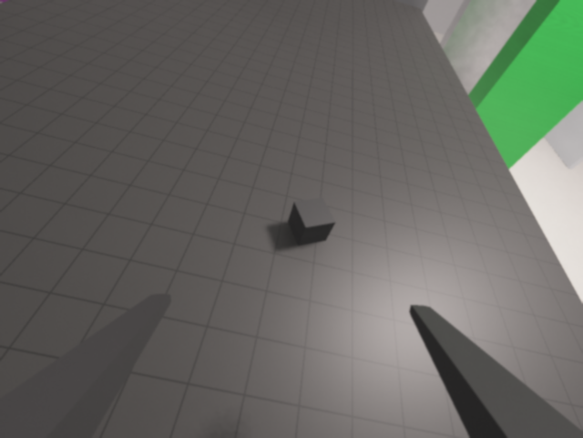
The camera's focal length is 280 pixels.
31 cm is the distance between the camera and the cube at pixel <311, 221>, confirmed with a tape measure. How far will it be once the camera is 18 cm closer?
13 cm
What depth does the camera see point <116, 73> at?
around 46.9 cm
